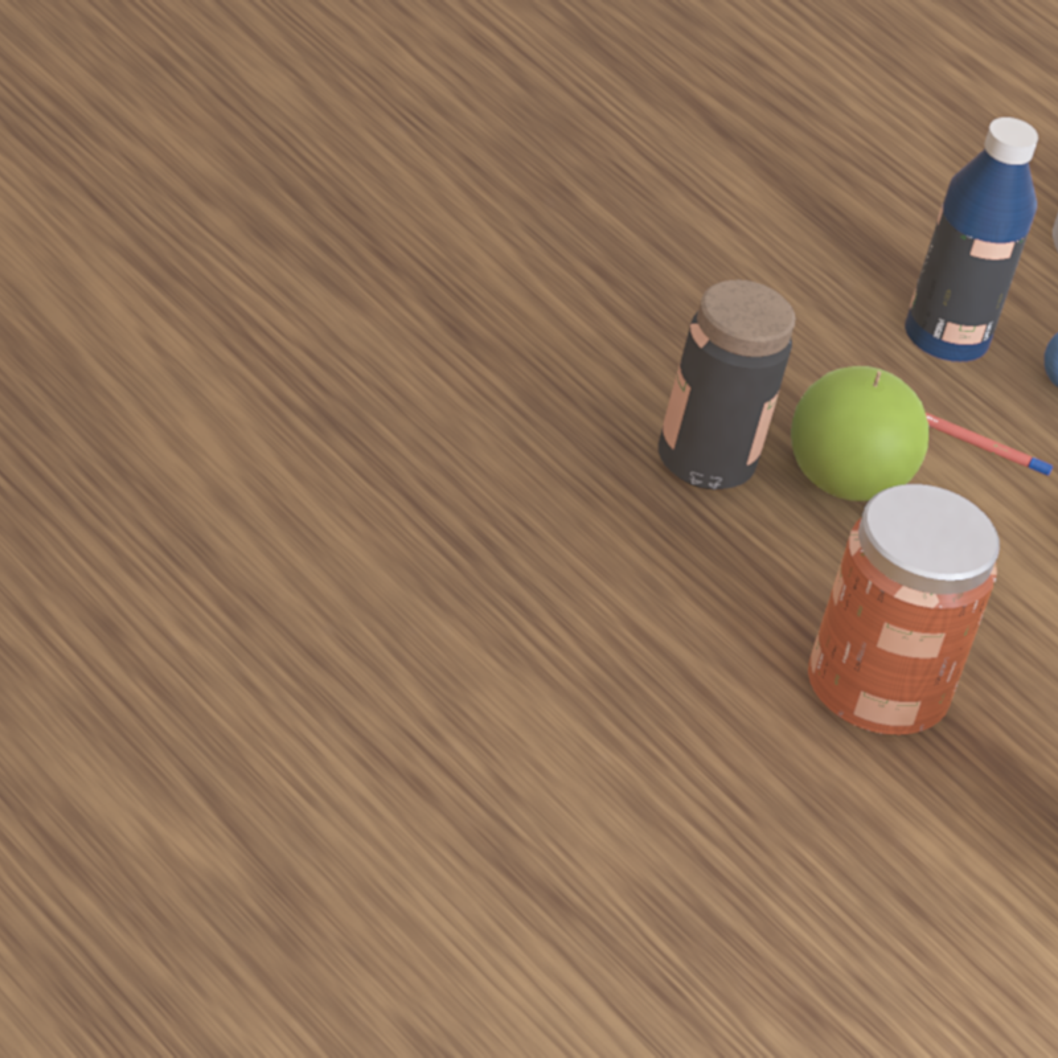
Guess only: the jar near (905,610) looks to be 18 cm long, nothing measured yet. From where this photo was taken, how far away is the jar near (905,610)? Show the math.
Real size ≈ 14.2 cm
Opposite edges: (865, 729), (945, 489)
Size in pixels = √((945 - 865)² + (729 - 489)²) = 253 px
Focal length ≈ 3690 px
Distance from the camera = focal length · real size / size in pixels = 3690 · 14.2 / 253 = 207.1 cm
